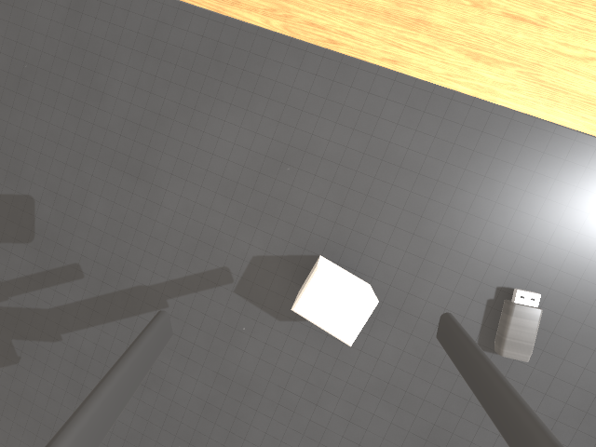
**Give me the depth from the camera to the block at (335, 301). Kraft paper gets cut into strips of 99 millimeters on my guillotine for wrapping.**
about 148 millimeters

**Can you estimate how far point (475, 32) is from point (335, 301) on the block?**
about 1073 millimeters

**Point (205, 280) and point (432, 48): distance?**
about 1012 millimeters

